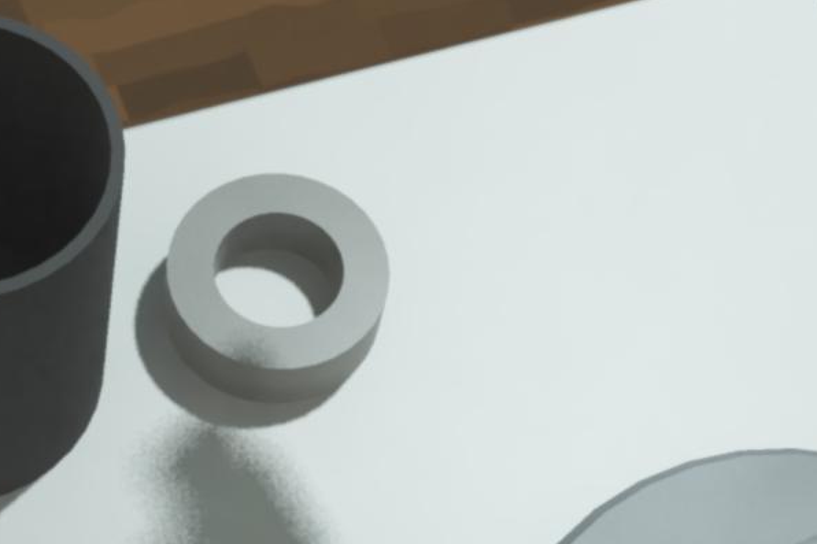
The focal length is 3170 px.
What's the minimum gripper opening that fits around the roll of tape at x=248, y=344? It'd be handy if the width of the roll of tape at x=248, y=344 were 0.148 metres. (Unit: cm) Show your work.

Depth ≈ 77.6 cm
Edge pixels: (167, 272), (384, 303)
Span in pixels = sqrt((384 - 167)^2 + (303 - 272)^2) = 219 px
Physical span = depth * span in pixels / focal length = 77.6 * 219 / 3170 = 5.4 cm
